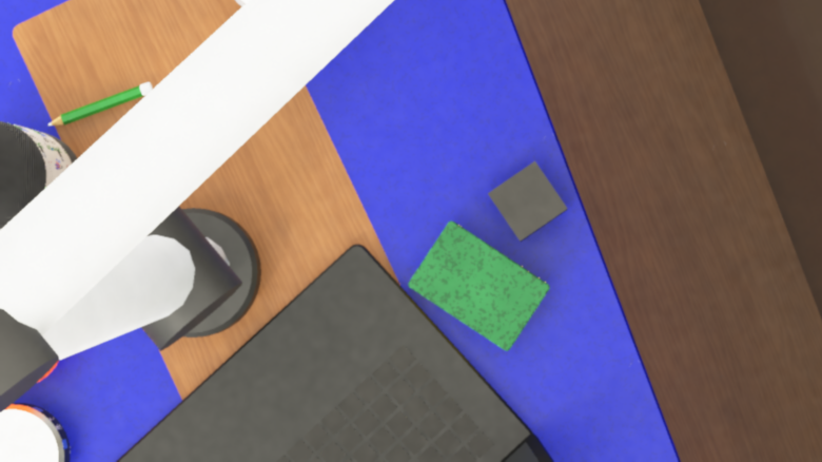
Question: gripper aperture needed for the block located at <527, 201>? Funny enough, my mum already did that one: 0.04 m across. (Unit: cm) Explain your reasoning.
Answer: Physical size: about 4.0 cm (from the question)
So the width is 4.0 cm.
